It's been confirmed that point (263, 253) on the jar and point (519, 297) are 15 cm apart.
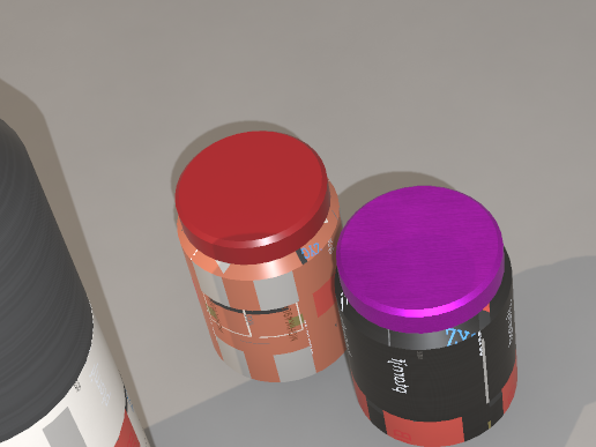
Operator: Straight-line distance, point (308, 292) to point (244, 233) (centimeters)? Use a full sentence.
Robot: Between point (308, 292) and point (244, 233), the distance is 5 cm.
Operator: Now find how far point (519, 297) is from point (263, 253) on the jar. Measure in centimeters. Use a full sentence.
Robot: The segment joining point (263, 253) on the jar and point (519, 297) has a length of 15 cm.
